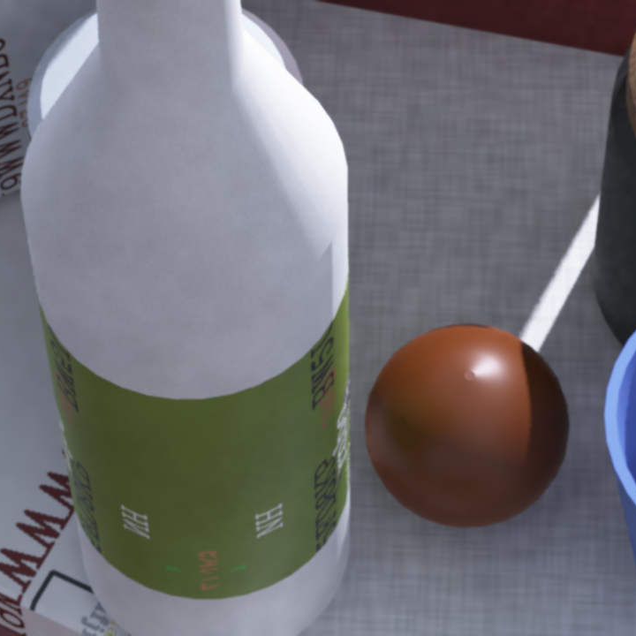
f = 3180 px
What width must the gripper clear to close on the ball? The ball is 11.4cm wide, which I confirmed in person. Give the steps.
True span ≈ 11.4 cm (from the question)
So the width is 11.4 cm.
